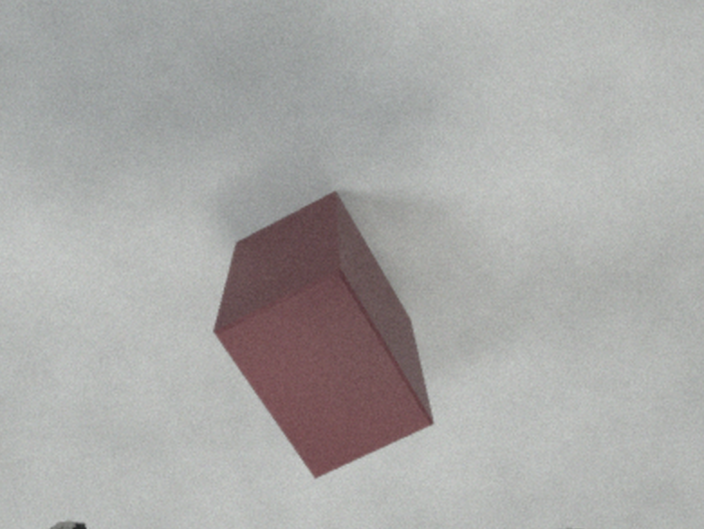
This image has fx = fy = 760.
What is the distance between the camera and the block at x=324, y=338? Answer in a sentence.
The depth is 0.247m.

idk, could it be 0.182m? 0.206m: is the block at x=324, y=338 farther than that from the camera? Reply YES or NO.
YES

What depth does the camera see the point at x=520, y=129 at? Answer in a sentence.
That's 0.294m.

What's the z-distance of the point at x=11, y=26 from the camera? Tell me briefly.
About 0.269m.

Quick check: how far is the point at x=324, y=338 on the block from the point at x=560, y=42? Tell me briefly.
Estimated: 0.143m.

